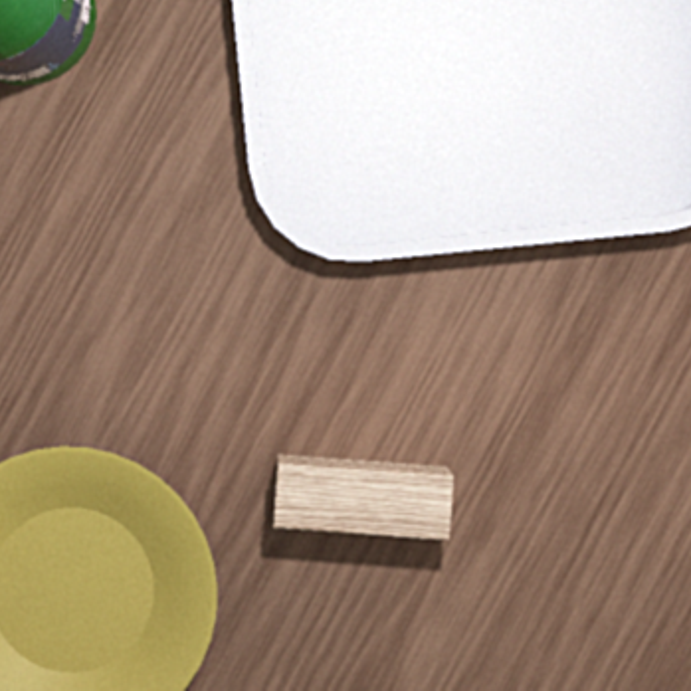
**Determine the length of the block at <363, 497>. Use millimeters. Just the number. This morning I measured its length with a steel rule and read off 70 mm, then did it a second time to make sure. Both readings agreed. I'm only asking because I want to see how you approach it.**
70

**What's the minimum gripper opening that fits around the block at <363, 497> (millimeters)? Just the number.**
29

